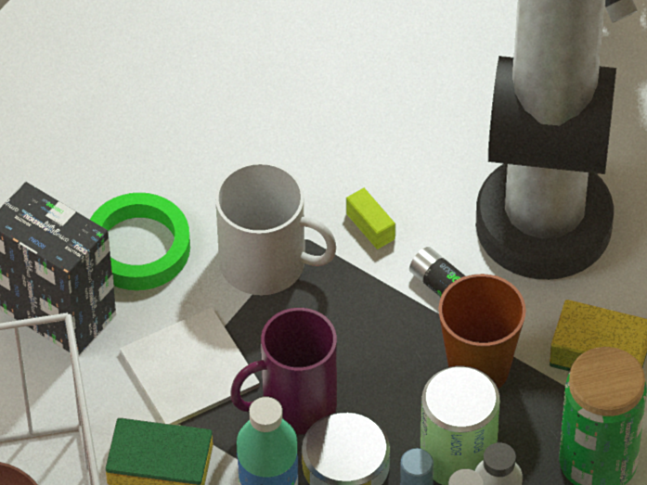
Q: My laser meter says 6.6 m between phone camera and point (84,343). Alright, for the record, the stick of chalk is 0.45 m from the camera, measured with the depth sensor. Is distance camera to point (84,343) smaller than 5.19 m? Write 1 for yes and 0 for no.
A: 0
